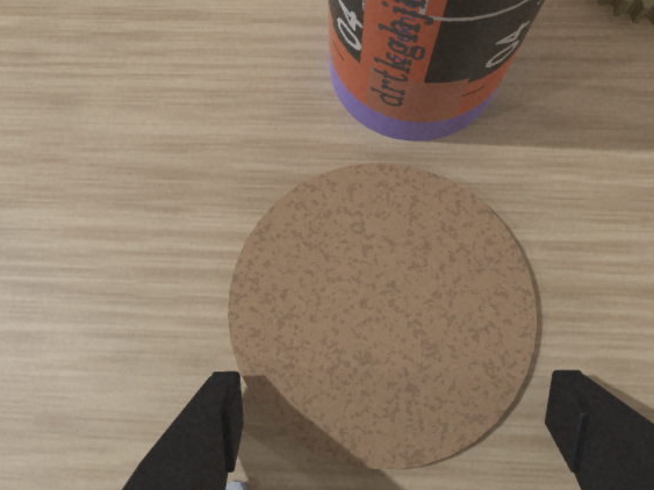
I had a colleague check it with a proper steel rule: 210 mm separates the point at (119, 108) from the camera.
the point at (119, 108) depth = 210 mm
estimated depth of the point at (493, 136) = 205 mm
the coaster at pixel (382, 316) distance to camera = 187 mm
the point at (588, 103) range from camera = 208 mm
